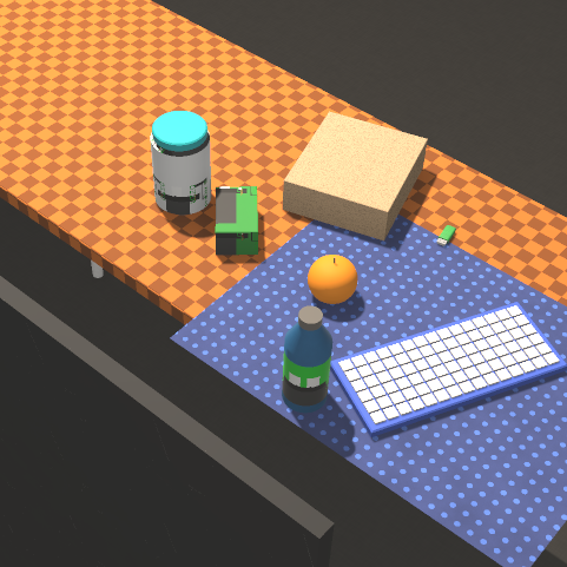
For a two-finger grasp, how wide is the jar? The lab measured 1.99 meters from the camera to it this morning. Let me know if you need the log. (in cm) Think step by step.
Distance = 199.0 cm (given)
Edge pixels: (152, 164), (210, 161)
Apparent size = √((210 - 152)² + (164 - 161)²) = 58 px
Focal length ≈ 1060 px
Actual size = distance · apparent size / focal length = 199.0 · 58 / 1060 = 10.9 cm
